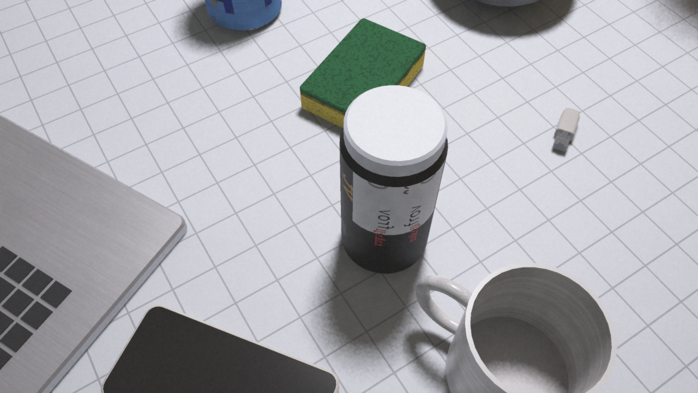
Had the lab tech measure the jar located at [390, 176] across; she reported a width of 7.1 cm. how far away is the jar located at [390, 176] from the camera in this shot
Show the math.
True size ≈ 7.1 cm (as stated)
Endpoints: (340, 179), (441, 179)
Apparent size = 441 - 340 = 101 px
Focal length ≈ 600 px
Distance = focal length × true size / apparent size = 600 × 7.1 / 101 = 42.2 cm
